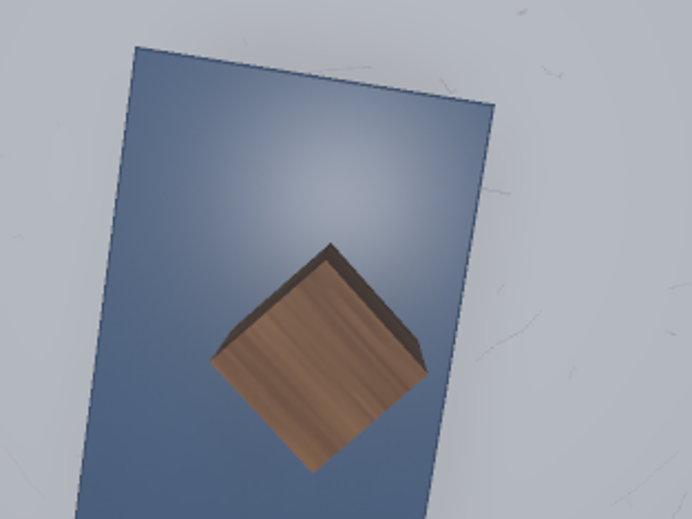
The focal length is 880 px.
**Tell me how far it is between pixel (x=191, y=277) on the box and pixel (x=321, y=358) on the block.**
4.8 cm

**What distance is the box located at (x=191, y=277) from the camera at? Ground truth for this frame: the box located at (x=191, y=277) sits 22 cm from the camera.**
22 cm

